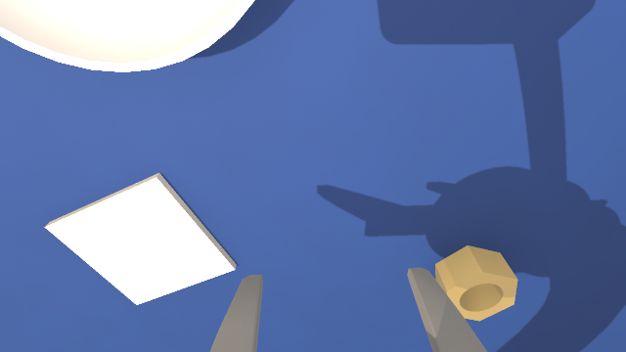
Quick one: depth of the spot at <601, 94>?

Roughly 154 mm.

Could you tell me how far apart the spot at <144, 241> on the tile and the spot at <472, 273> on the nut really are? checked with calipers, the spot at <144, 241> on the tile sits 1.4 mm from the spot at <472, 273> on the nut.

I think there's been a mix-up: it looks like 180 mm, not 1.4 mm.

